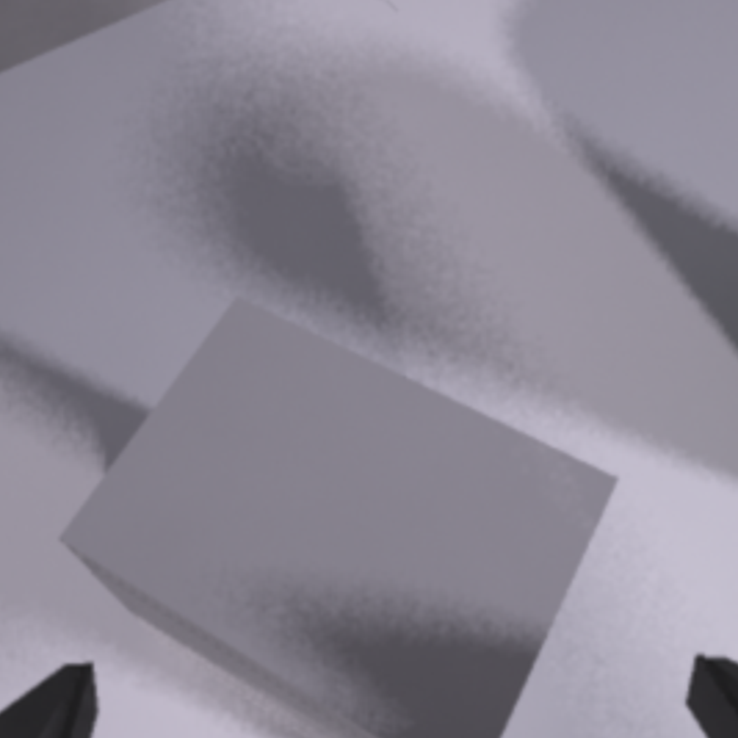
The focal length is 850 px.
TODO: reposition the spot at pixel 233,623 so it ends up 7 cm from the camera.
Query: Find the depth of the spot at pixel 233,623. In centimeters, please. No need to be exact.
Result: 12 cm
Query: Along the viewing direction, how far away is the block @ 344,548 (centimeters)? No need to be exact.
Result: 13 cm
